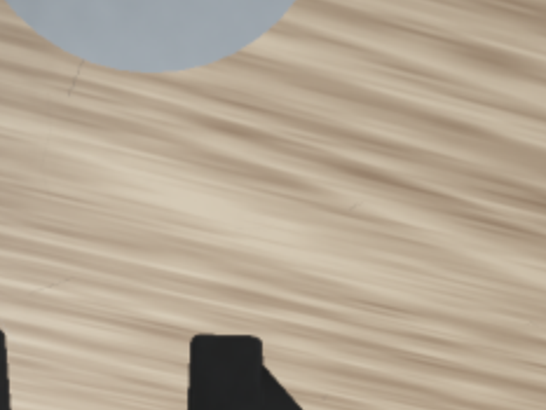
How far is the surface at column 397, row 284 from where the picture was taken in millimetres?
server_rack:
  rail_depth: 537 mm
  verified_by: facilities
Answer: 332 mm.
